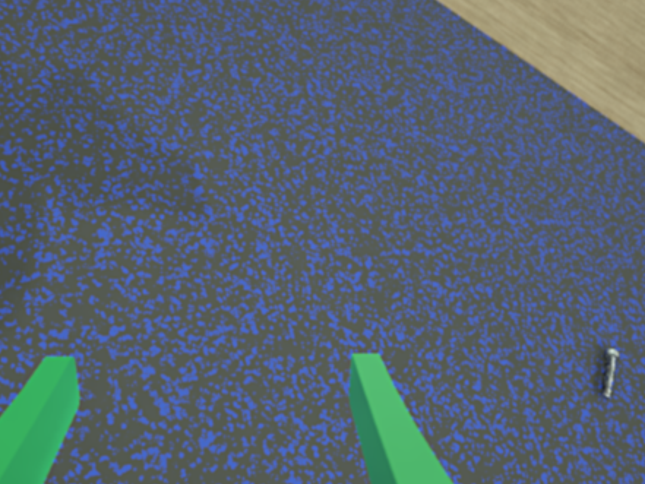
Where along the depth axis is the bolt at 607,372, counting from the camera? approximately 12 inches
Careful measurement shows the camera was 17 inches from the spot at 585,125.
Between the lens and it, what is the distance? 17 inches
